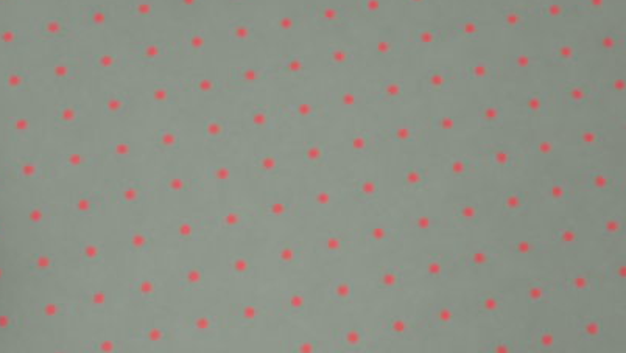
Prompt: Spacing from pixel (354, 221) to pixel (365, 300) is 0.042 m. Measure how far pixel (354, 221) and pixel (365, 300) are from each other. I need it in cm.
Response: 4.2 cm.

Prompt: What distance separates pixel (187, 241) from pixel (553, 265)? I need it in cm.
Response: 19.5 cm.

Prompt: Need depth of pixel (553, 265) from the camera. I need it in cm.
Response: 43.1 cm.

